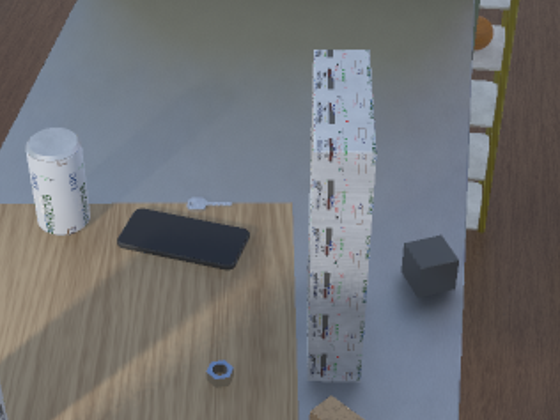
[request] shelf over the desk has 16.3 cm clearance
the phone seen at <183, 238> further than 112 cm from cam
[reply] Yes
